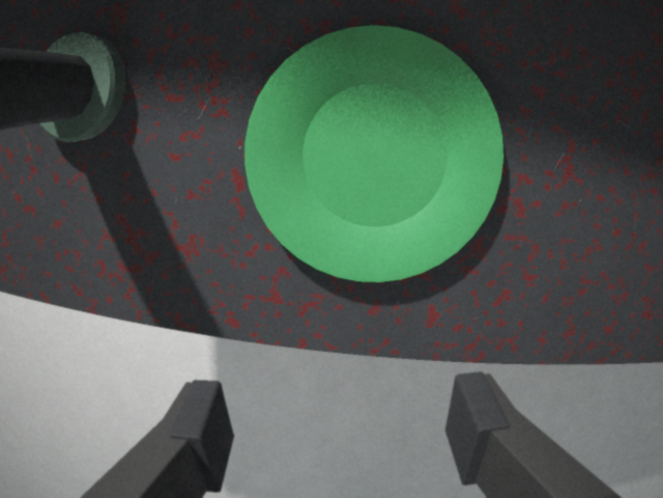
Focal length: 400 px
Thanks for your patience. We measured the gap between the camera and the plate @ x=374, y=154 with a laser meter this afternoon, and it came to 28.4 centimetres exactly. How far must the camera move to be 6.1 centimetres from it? It works out to 22.3 centimetres.
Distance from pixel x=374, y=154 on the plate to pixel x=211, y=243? Straight line: 14.6 centimetres.
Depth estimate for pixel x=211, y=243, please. It's 31.3 centimetres away.
